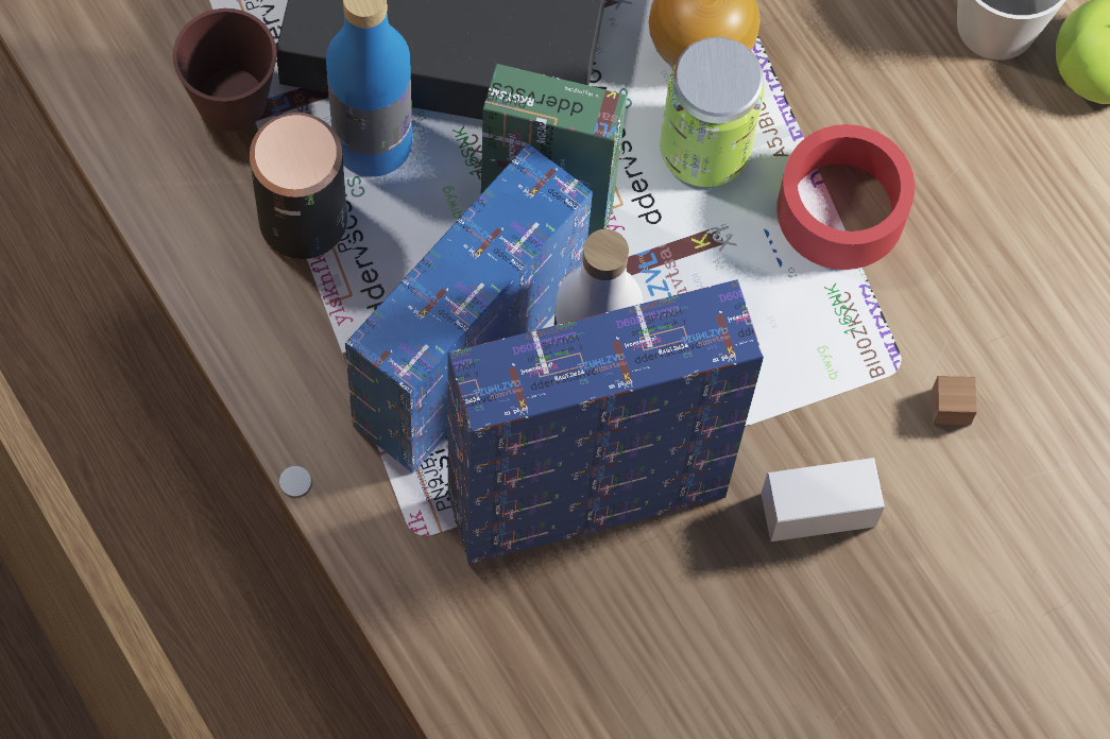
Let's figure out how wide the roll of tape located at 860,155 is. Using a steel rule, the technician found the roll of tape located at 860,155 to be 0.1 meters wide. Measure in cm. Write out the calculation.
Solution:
Actual size ~ 10.0 cm (from the question)
So the width is 10.0 cm.
